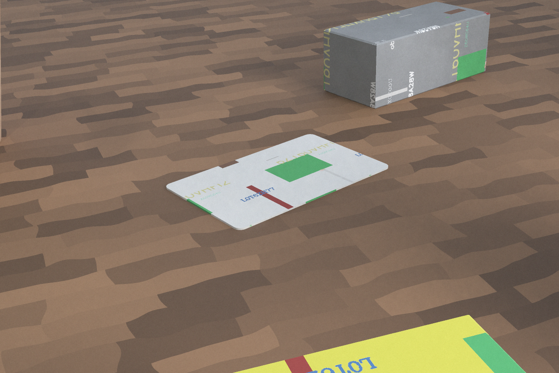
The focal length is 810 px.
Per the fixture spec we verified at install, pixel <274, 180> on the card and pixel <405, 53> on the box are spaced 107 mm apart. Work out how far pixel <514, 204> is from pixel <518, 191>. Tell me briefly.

Taking depth into account, pixel <514, 204> and pixel <518, 191> are 11 mm apart.

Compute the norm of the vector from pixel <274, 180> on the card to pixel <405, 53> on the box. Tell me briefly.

From pixel <274, 180> on the card to pixel <405, 53> on the box it is 107 mm.

